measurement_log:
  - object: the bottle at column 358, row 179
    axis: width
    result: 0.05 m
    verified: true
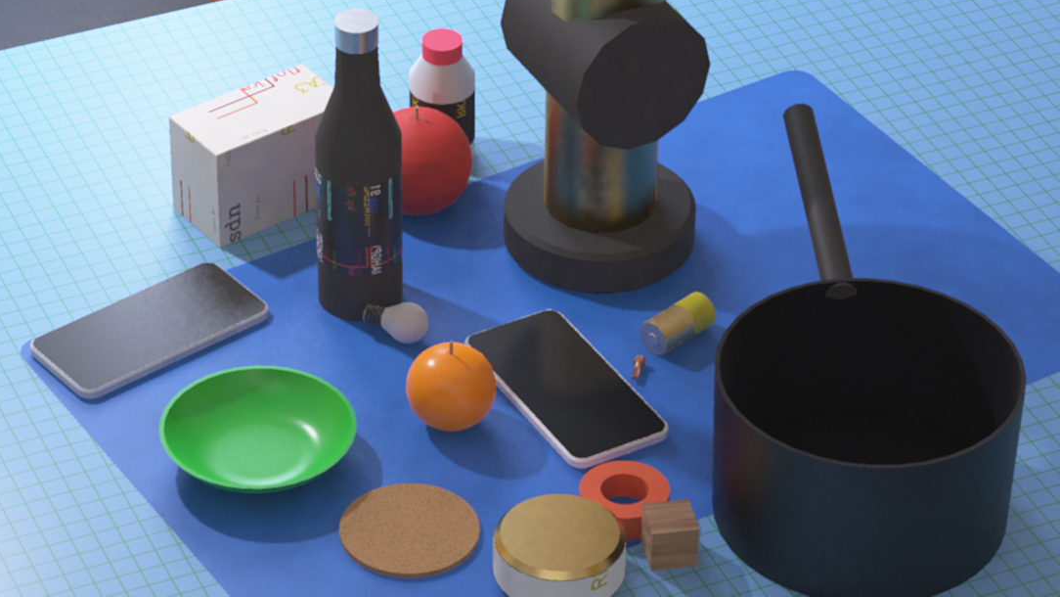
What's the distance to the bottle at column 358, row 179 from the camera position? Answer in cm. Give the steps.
True size = 5.0 cm, as given
Edge pixels: (315, 165), (401, 164)
Apparent size = sqrt((401 - 315)^2 + (165 - 164)^2) = 86 px
Focal length: about 4020 px
Depth = focal length * true size / apparent size = 4020 * 5.0 / 86 = 233.7 cm
